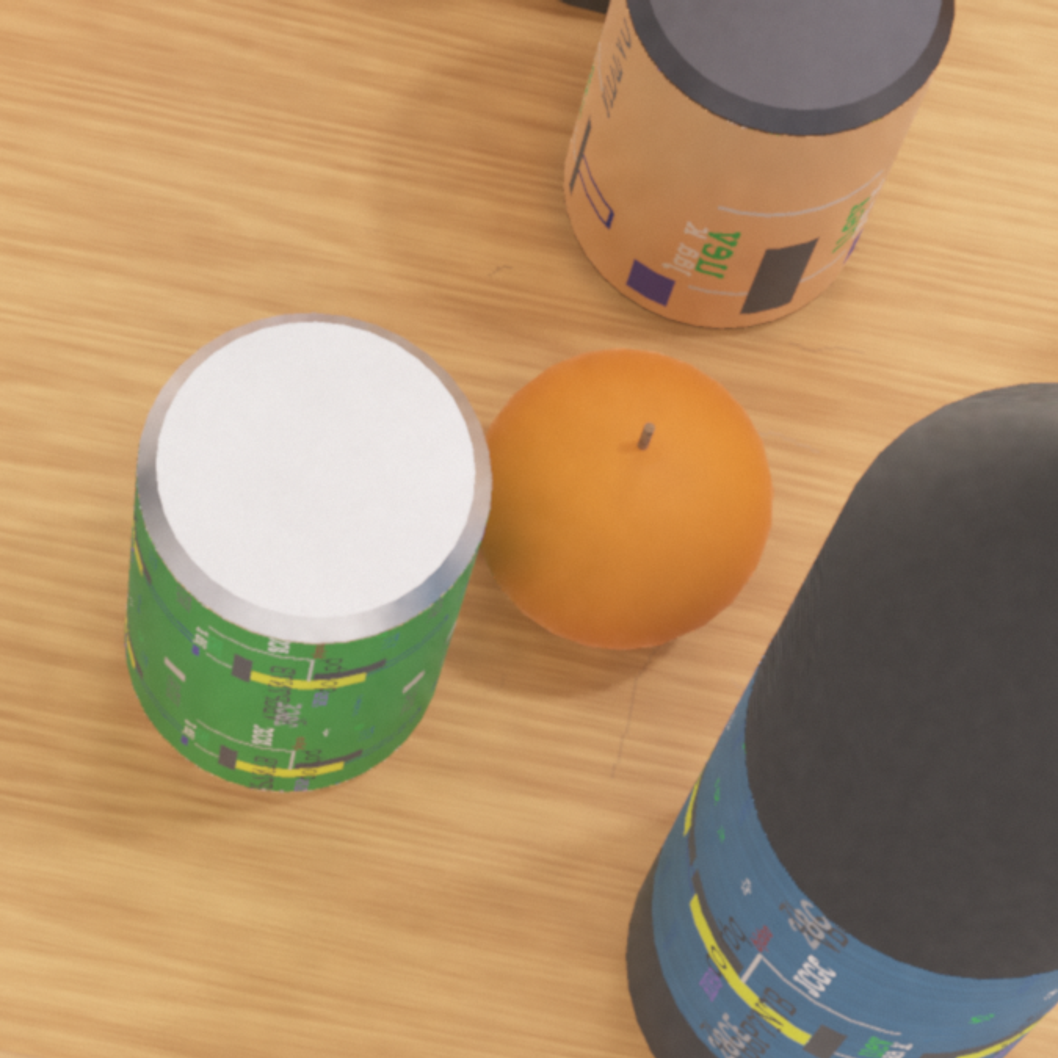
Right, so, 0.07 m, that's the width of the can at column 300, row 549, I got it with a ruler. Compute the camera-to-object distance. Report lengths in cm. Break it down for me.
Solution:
Physical size = 7.0 cm (given)
Endpoints: (134, 505), (462, 599)
Apparent size = sqrt((462 - 134)^2 + (599 - 505)^2) = 341 px
Focal length: about 3840 px
Distance = focal length * physical size / apparent size = 3840 * 7.0 / 341 = 78.8 cm
